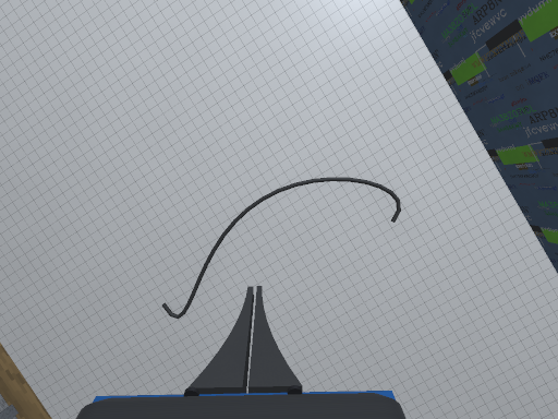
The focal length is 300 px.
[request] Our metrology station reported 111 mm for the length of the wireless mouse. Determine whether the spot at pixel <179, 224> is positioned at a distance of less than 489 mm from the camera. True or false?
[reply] true
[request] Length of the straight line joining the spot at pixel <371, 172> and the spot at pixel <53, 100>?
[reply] 376 mm
